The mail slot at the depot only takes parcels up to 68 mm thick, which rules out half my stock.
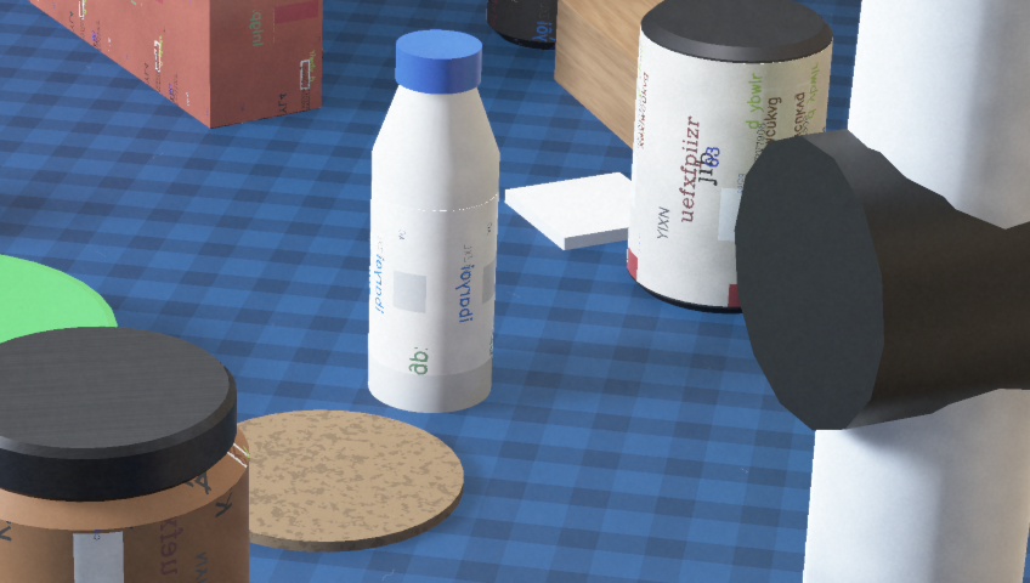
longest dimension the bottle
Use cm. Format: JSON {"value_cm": 13.8}
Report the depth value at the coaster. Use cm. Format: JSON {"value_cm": 101.7}
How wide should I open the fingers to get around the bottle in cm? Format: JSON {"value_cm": 4.5}
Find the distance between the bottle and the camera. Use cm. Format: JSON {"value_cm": 104.5}
